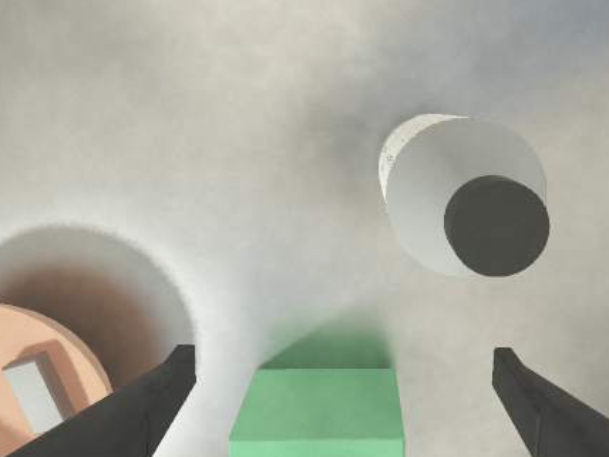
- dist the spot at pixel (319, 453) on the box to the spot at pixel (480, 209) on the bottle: 18 cm
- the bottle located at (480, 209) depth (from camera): 15.6 cm
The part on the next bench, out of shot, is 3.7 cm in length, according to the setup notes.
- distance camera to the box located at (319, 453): 28 cm
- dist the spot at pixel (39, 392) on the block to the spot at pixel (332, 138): 24.3 cm
